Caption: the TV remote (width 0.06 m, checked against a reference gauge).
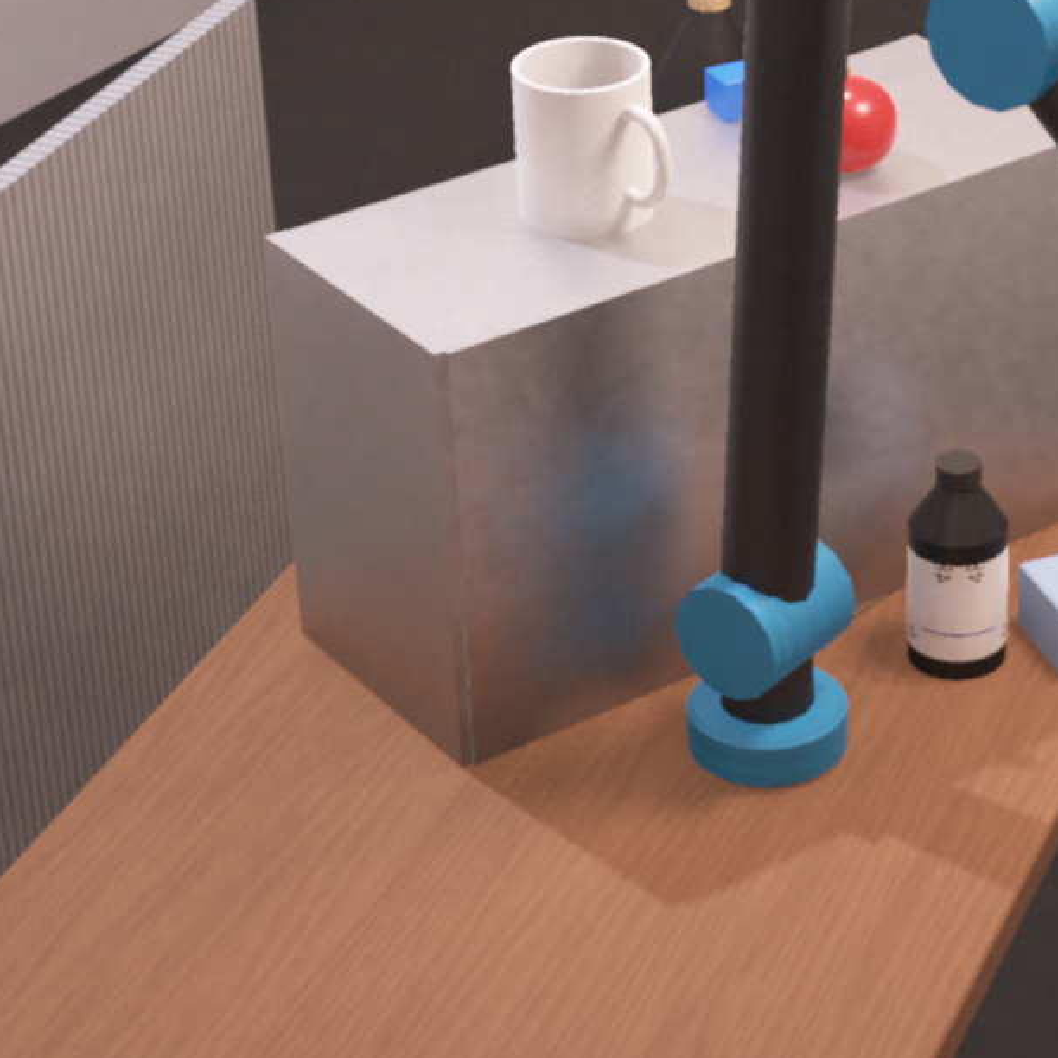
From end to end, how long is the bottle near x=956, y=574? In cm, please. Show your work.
Distance from the camera ≈ 229.2 cm
Edges: (957, 450), (957, 680)
Apparent size = 680 − 450 = 230 px
Focal length ≈ 3580 px
True size = distance from the camera × apparent size / focal length = 229.2 × 230 / 3580 = 14.7 cm
